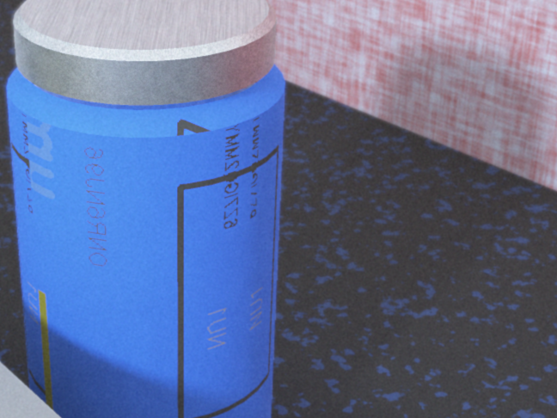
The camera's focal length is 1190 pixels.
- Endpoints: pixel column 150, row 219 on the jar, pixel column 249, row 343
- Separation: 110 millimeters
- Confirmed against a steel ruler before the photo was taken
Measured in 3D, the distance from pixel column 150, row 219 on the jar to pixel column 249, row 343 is 110 millimeters.
